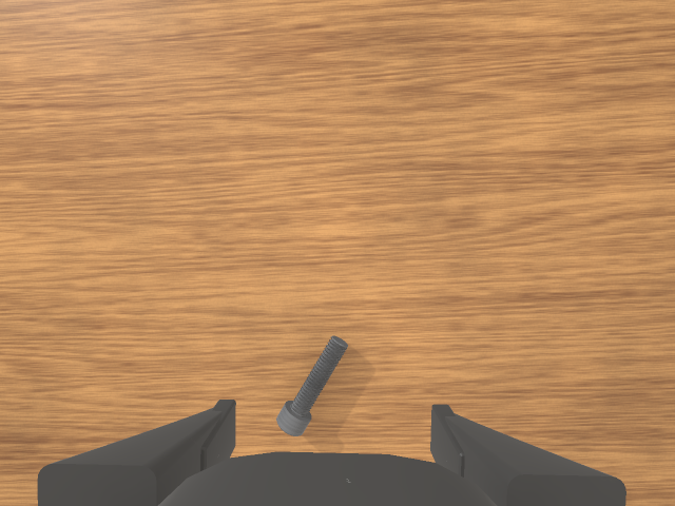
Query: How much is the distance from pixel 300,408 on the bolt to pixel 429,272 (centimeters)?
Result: 7.5 cm
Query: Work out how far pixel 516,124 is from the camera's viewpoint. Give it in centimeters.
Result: 15.6 cm
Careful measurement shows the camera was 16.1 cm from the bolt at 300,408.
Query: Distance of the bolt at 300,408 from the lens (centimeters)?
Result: 16.1 cm
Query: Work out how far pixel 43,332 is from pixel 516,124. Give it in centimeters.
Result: 21.7 cm
